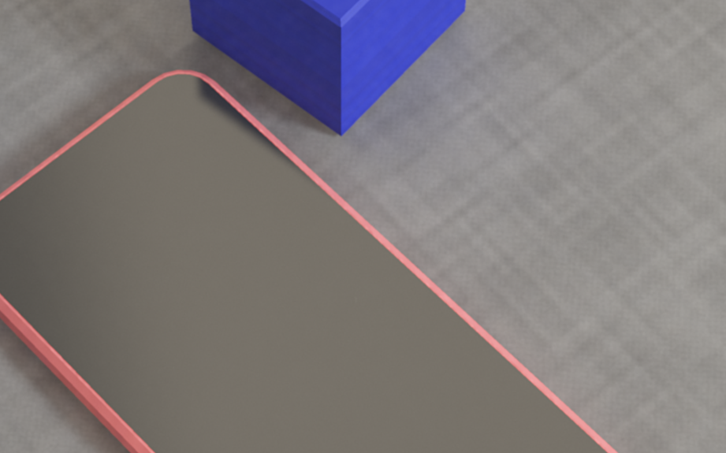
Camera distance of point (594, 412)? Approx. 0.455 metres
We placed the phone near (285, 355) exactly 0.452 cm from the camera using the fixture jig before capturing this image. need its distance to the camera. 0.452 cm can't be right. It looks like about 0.452 metres.
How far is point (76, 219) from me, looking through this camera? Approx. 0.467 metres
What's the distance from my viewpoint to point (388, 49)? Approx. 0.478 metres
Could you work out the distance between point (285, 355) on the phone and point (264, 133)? Approx. 0.054 metres
